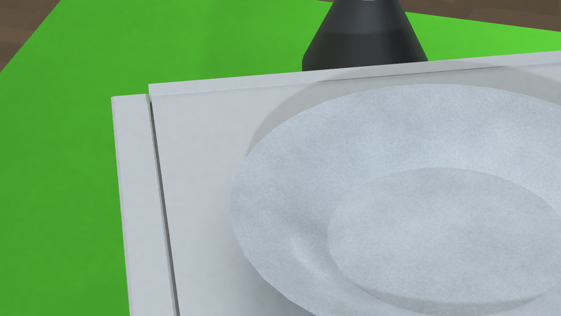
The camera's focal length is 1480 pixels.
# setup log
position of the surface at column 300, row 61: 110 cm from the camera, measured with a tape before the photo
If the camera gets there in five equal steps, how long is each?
22 cm.

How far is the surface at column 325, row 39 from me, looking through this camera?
79.1 cm.

